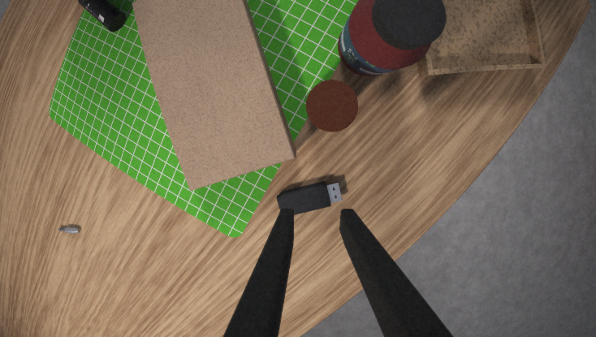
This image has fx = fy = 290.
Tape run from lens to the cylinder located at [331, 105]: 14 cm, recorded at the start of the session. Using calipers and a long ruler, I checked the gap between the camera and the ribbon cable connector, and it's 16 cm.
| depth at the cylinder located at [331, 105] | 14 cm |
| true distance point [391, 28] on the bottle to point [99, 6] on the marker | 21 cm |
